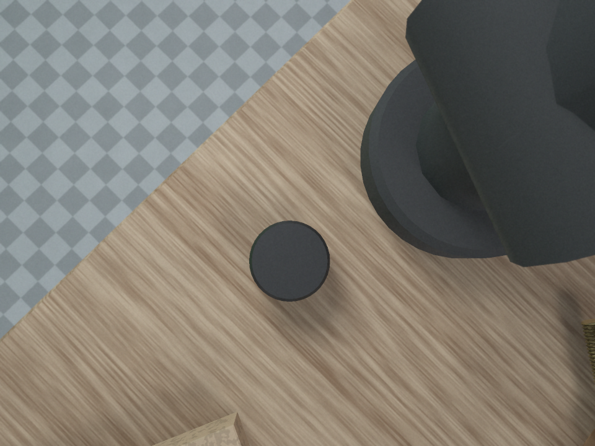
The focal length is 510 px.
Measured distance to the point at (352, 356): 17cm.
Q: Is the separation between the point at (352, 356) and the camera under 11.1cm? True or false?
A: False
